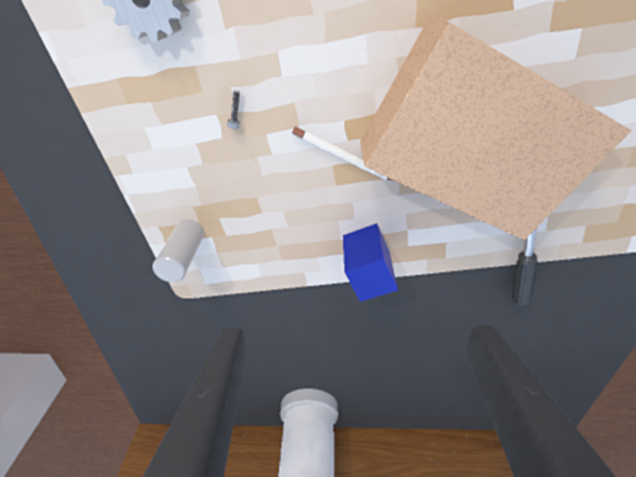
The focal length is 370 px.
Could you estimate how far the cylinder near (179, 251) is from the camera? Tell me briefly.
Estimated at 35.7 cm.
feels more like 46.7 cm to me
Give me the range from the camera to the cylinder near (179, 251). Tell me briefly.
Maybe 35.7 cm.
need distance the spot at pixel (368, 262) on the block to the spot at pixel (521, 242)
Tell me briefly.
approx 18.2 cm
